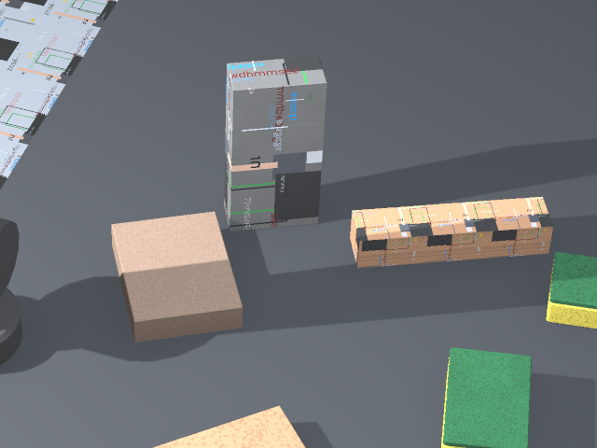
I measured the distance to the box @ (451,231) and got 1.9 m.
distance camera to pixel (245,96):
1.83 m
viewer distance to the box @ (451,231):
1.9 m
